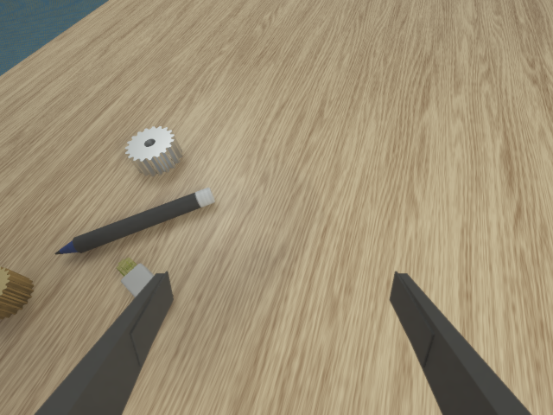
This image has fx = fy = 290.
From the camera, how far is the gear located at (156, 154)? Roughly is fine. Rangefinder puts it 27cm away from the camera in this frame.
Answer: The camera is 27cm from the gear located at (156, 154).
